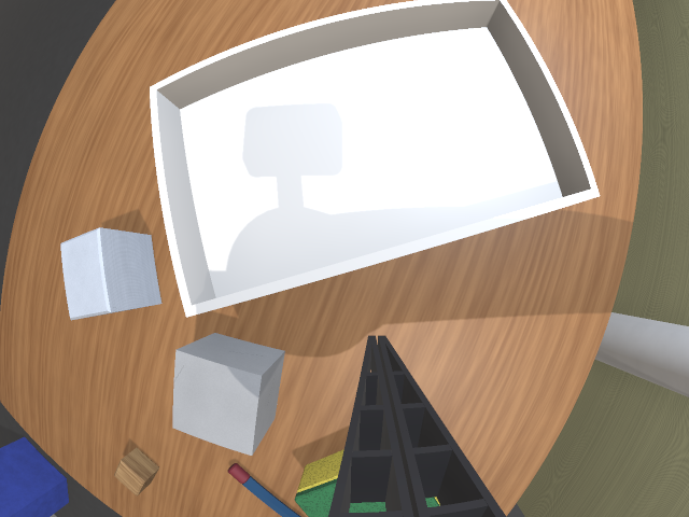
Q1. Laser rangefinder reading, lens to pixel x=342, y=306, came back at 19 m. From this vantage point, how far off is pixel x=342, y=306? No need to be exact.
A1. I think there's been a mix-up: it looks like 19 cm, not 19 m.

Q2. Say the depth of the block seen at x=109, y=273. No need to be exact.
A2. about 15 cm

